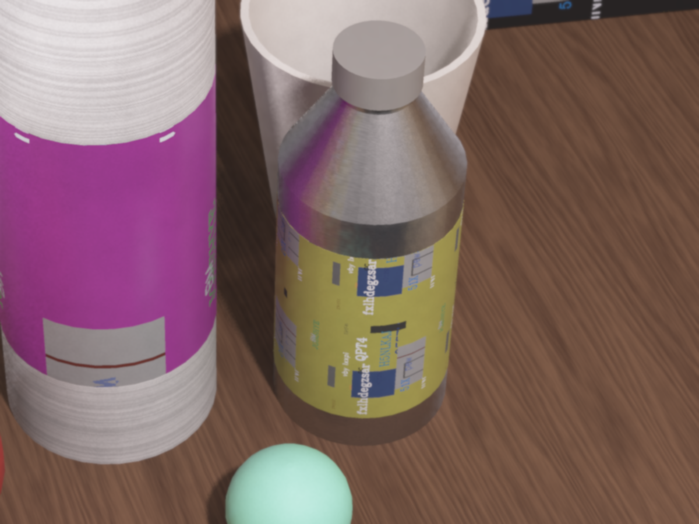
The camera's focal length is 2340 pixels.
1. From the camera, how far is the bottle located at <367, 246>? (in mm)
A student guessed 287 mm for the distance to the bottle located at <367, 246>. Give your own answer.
About 768 millimetres
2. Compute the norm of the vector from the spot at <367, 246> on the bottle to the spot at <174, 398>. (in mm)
About 98 millimetres
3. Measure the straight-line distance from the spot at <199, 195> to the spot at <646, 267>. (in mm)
About 220 millimetres
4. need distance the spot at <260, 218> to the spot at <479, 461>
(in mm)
About 148 millimetres
